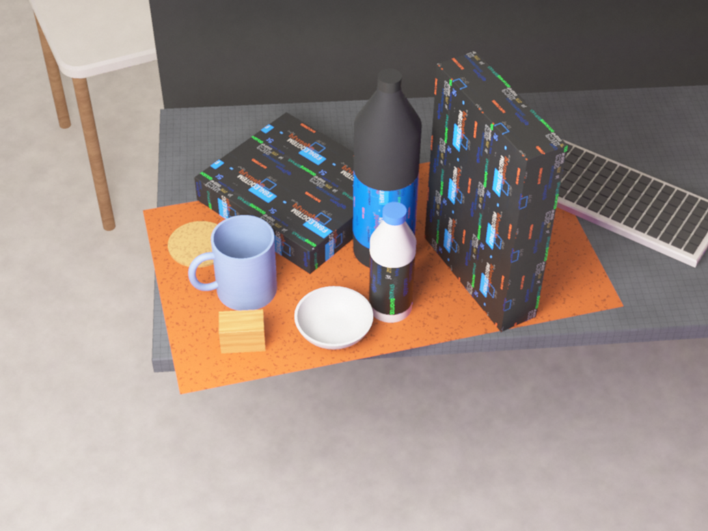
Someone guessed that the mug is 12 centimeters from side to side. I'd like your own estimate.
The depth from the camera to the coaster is 174 centimeters.
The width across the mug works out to 10 centimeters.
